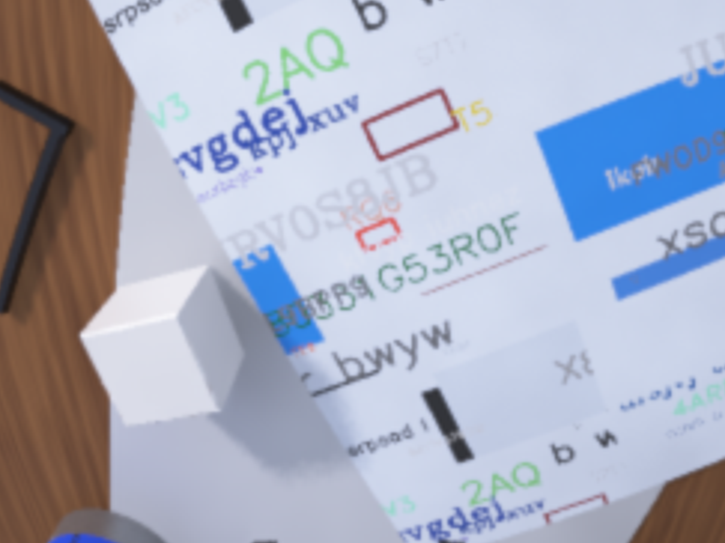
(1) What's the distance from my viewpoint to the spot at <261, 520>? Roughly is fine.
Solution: Approximately 25 centimetres.
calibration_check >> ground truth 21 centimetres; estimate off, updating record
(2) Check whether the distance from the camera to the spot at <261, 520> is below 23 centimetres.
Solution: Yes.
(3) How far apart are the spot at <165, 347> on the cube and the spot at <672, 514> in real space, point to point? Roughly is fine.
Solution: I get 17 centimetres.
